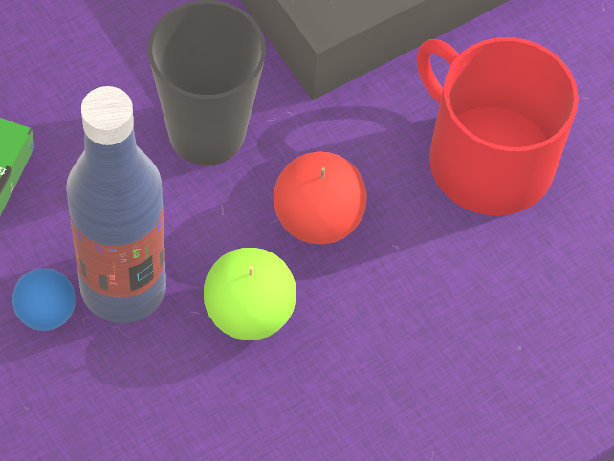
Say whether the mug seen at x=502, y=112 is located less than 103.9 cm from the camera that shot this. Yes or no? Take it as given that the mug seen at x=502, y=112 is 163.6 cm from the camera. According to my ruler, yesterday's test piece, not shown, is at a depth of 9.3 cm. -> No.
